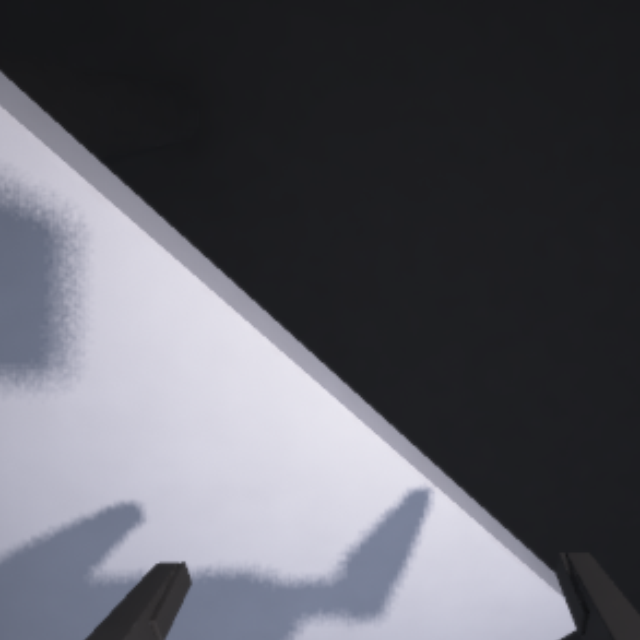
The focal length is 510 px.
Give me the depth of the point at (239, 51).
104.3 cm
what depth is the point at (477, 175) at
109.7 cm
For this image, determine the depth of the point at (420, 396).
126.5 cm
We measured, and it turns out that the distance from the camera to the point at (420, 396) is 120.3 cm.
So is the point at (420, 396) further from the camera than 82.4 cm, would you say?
yes
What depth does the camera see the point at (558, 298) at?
112 cm
